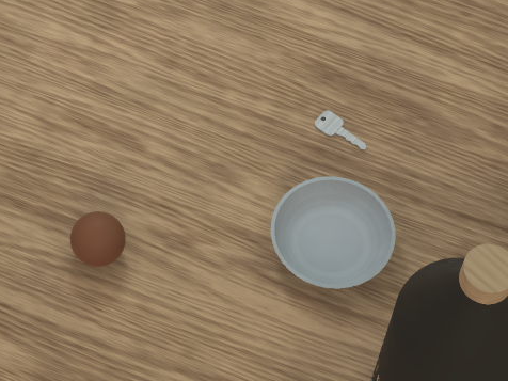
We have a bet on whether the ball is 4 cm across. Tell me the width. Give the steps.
Depth ≈ 117.8 cm
Edges: (70, 239), (125, 239)
Size in pixels = 125 - 70 = 55 px
Focal length ≈ 1540 px
True size = depth * size in pixels / focal length = 117.8 * 55 / 1540 = 4.2 cm
